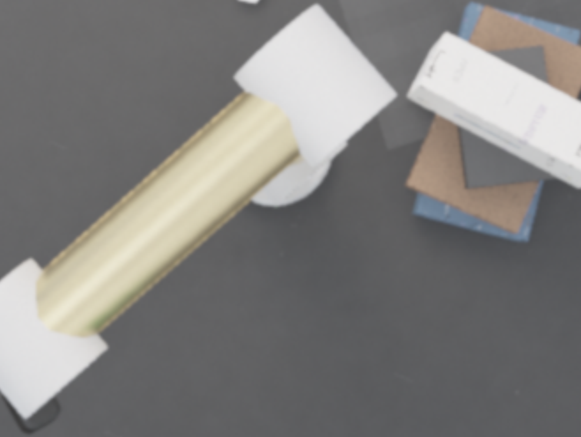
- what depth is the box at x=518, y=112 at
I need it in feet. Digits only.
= 7.8
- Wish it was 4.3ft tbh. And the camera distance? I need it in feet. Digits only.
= 7.8
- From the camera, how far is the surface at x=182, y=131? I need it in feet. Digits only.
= 8.8
